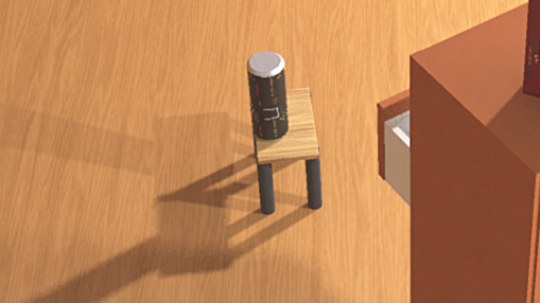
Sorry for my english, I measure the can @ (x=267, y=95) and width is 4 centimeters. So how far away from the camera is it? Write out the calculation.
Real span ≈ 4.0 cm (given)
Edge pixels: (249, 97), (285, 94)
Span in pixels = √((285 − 249)² + (97 − 94)²) = 36 px
Focal length ≈ 1580 px
Distance from the camera = focal length × real span ÷ span in pixels = 1580 × 4.0 ÷ 36 = 175.6 cm
